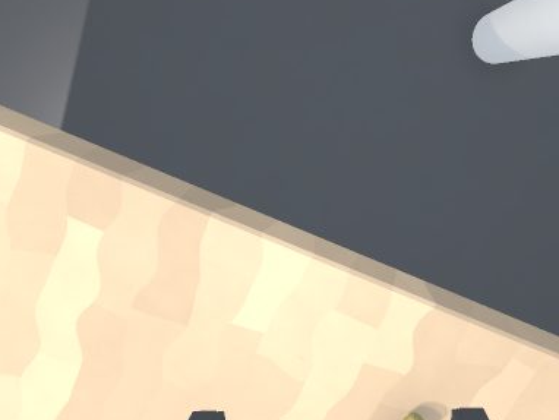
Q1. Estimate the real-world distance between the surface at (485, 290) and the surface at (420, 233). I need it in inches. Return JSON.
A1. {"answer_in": 7.9}

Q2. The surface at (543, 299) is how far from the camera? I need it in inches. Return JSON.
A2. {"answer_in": 36.3}

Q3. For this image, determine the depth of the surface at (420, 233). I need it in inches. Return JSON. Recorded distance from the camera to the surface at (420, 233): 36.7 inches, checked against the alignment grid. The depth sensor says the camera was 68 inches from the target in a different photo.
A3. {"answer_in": 36.7}

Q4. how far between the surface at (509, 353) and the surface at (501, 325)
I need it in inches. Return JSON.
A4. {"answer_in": 0.6}

